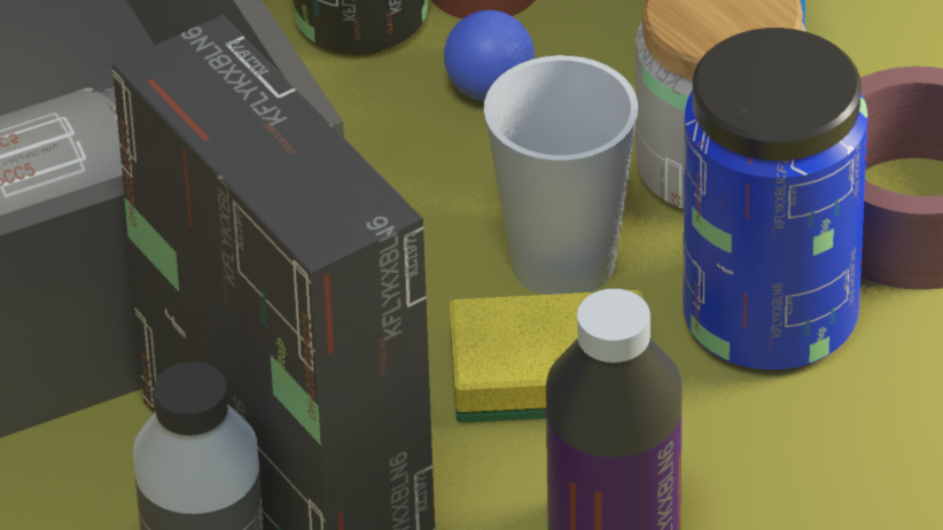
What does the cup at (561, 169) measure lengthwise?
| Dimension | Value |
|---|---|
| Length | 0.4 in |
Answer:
0.4 in can't be right. It looks like about 0.4 ft.
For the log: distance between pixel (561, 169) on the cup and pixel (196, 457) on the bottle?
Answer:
Roughly 0.8 ft.
